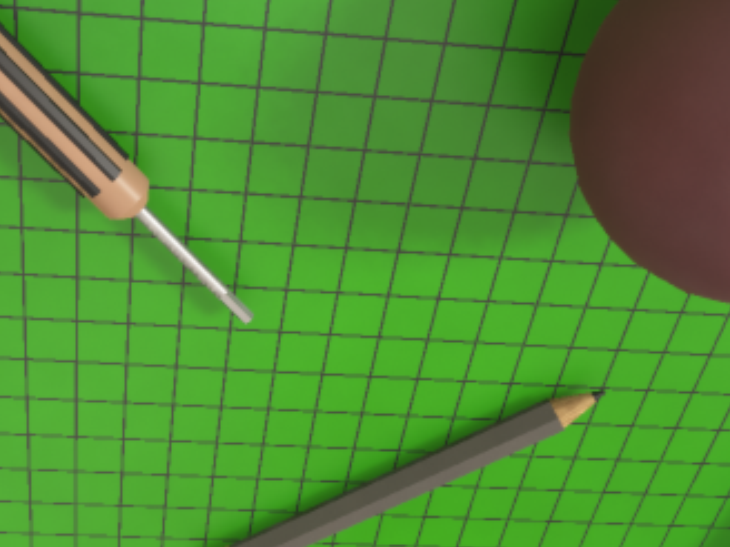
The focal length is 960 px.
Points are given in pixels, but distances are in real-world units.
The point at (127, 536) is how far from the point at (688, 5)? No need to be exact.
~20 centimetres

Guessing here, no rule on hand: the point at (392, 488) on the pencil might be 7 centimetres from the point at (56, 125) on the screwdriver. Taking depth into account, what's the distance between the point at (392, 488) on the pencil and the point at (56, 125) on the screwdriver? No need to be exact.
~14 centimetres

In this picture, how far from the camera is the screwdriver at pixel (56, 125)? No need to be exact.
~19 centimetres

